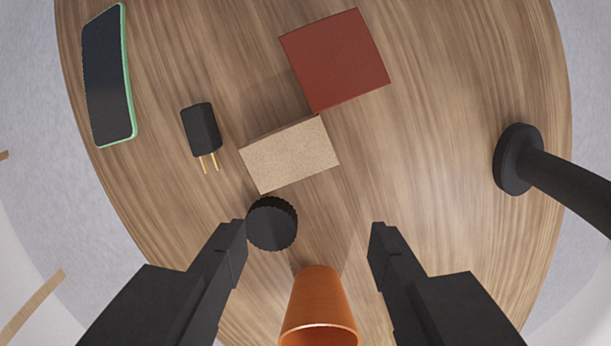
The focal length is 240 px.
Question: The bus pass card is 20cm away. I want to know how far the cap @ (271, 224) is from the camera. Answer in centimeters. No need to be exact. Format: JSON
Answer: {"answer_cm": 22}

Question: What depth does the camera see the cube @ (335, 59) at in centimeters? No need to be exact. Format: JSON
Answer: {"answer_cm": 14}

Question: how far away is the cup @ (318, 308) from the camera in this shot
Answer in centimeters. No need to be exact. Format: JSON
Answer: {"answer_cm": 19}

